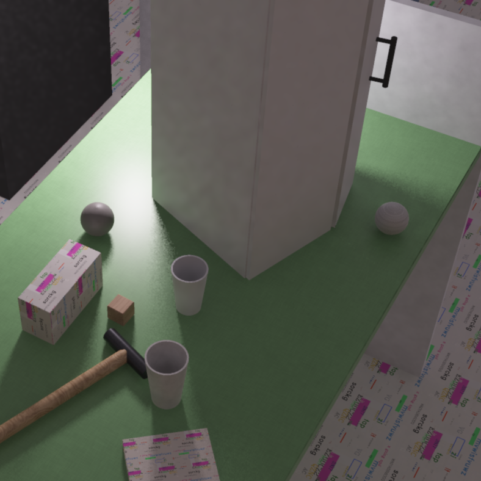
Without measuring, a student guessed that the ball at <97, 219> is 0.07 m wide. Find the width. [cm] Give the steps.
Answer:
Distance ≈ 205.6 cm
Edge pixels: (80, 219), (114, 219)
Span in the image = 114 - 80 = 34 px
Focal length ≈ 1070 px
Physical span = distance × span in the image / focal length = 205.6 × 34 / 1070 = 6.5 cm
